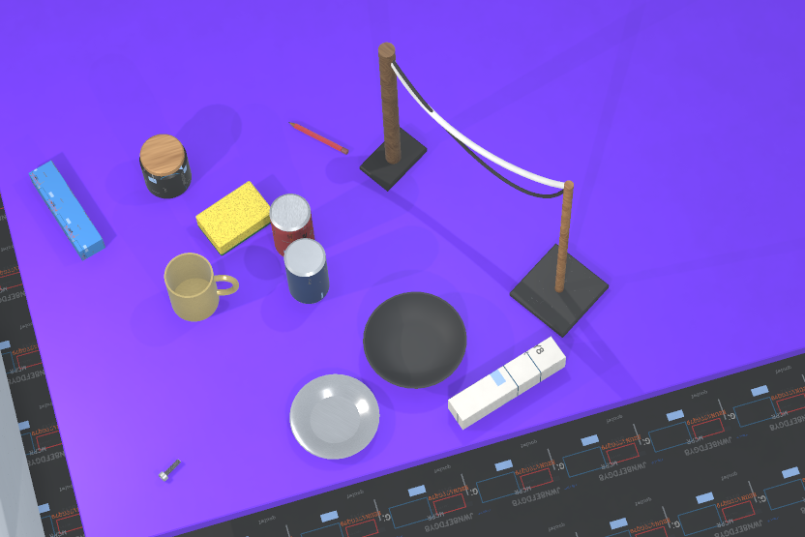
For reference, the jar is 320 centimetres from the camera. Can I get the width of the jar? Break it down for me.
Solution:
Distance ≈ 320.0 cm (your figure)
Edges: (143, 171), (188, 160)
Size in the image = √((188 − 143)² + (171 − 160)²) = 46 px
Focal length ≈ 2420 px
True size = distance × size in the image ÷ focal length = 320.0 × 46 ÷ 2420 = 6.1 cm
